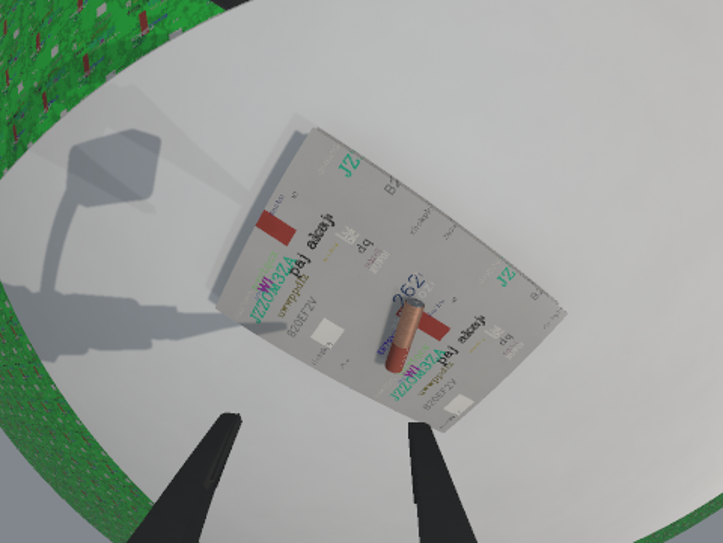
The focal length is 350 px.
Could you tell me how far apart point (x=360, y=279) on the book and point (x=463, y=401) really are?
The segment joining point (x=360, y=279) on the book and point (x=463, y=401) has a length of 0.107 m.
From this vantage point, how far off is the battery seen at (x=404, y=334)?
The battery seen at (x=404, y=334) is at a depth of 0.178 m.
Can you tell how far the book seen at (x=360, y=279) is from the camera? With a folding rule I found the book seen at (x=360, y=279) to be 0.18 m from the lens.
Seen from the camera, the book seen at (x=360, y=279) lies at a depth of 0.18 m.
